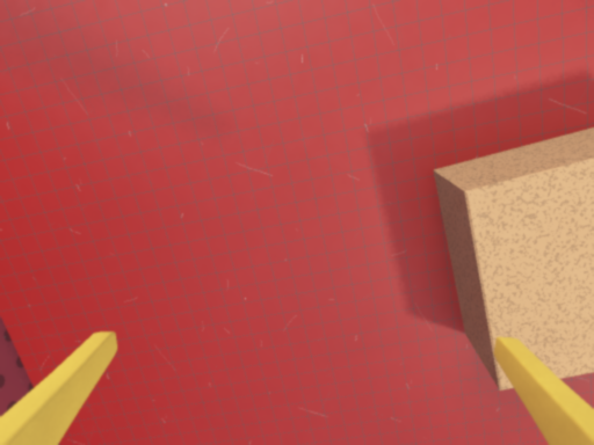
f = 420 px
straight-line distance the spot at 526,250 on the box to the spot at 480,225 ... 2.2 cm
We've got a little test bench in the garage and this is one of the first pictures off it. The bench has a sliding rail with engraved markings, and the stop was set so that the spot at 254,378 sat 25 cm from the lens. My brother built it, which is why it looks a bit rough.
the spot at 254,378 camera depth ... 25 cm
